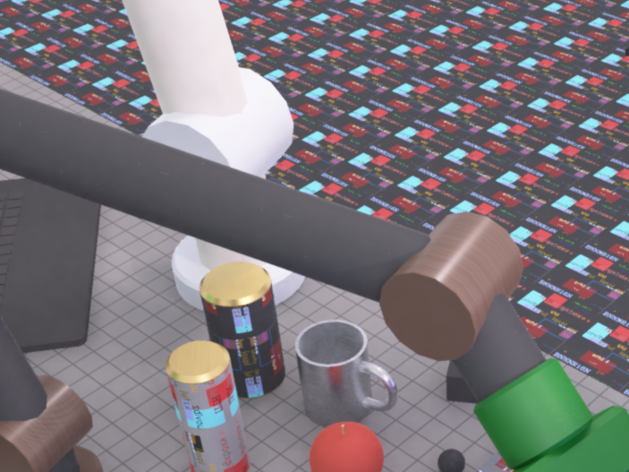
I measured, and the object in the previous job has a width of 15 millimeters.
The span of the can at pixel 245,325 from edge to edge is 63 millimeters.
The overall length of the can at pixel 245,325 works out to 133 millimeters.
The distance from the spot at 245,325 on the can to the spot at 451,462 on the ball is 227 millimeters.
